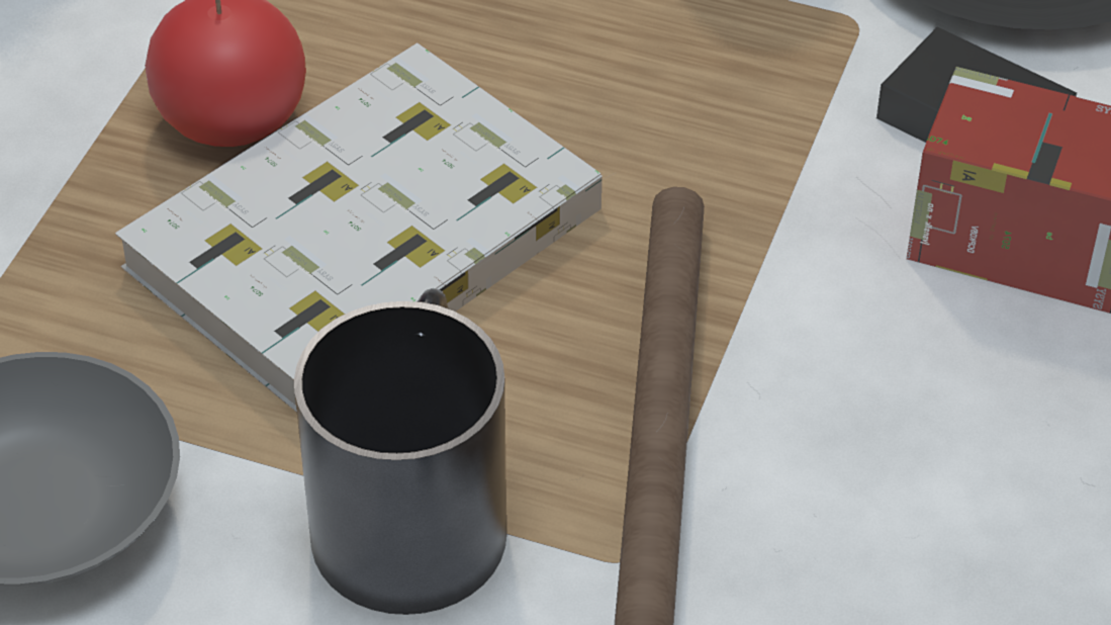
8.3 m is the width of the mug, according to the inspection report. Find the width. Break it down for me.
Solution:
8.3 m can't be right, so I'll go by the picture.
Depth ≈ 106.8 cm
Edge pixels: (303, 464), (505, 442)
Apparent size = sqrt((505 - 303)^2 + (464 - 442)^2) = 203 px
Focal length ≈ 2620 px
Actual size = depth * apparent size / focal length = 106.8 * 203 / 2620 = 8.3 cm
